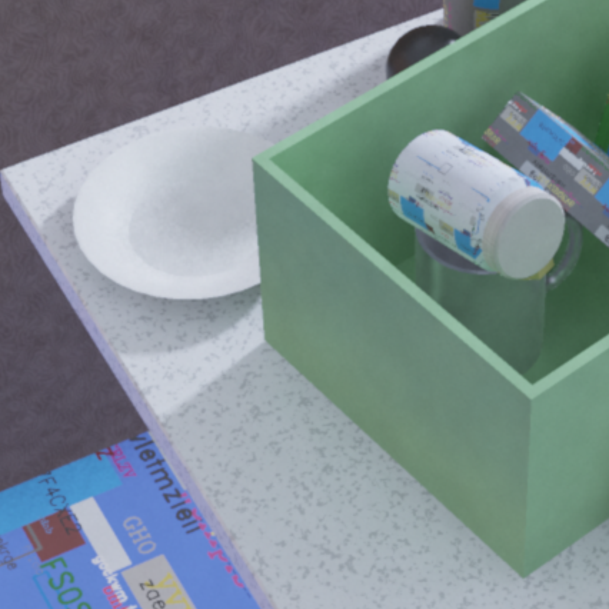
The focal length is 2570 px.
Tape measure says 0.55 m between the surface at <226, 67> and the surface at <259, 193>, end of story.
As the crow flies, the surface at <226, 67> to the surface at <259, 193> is 0.55 m.
